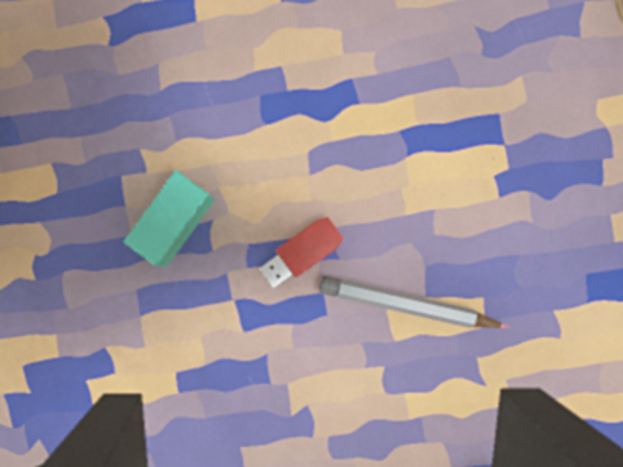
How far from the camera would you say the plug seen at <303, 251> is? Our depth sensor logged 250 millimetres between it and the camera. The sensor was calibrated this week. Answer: 250 millimetres
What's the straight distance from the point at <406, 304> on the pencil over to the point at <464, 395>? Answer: 57 millimetres
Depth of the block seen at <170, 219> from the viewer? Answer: 237 millimetres
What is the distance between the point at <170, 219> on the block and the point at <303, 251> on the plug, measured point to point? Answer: 66 millimetres
